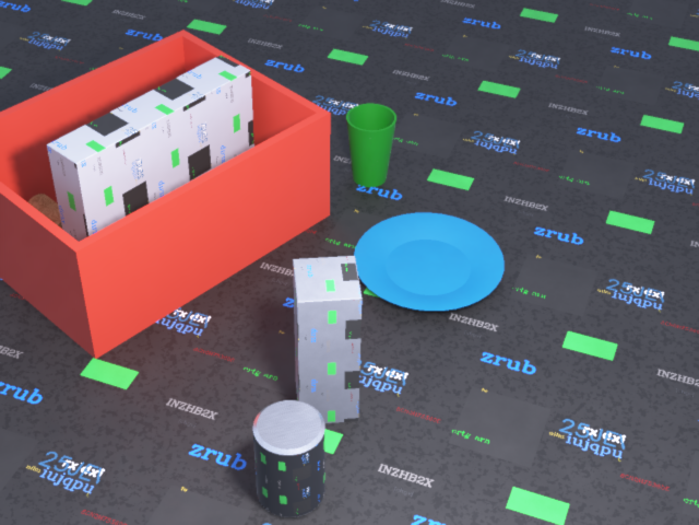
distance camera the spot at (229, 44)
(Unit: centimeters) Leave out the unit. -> 197.8
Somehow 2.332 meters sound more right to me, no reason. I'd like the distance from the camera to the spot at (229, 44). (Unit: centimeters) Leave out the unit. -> 197.8
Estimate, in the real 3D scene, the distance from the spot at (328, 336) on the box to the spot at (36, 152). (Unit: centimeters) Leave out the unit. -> 56.2
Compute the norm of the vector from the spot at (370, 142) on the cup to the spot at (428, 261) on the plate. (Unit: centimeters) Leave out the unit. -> 19.4
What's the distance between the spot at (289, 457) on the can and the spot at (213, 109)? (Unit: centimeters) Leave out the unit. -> 54.1
